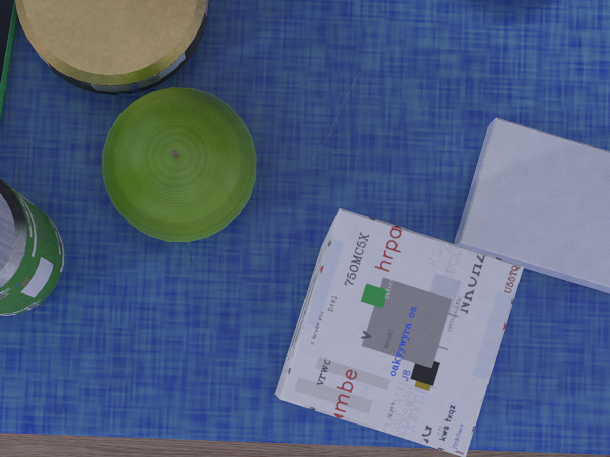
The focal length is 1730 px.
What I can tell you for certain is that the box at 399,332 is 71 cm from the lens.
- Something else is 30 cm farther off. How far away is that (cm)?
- 101 cm.
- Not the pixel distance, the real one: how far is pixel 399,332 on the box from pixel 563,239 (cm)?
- 21.7 cm.
